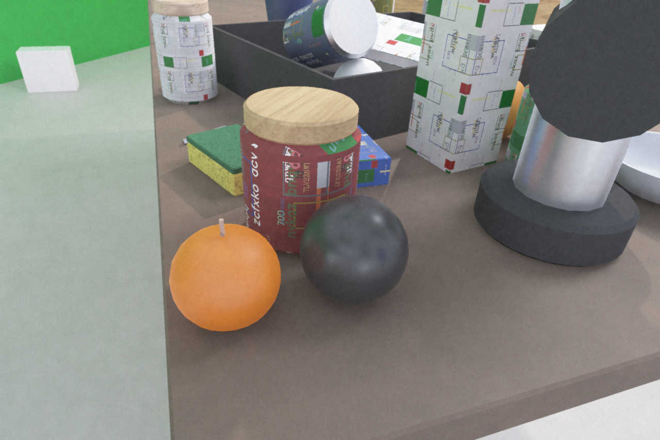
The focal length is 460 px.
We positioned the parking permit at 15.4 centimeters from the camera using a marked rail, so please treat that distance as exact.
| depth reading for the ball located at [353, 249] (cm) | 24.8 |
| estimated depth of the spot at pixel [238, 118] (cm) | 55 |
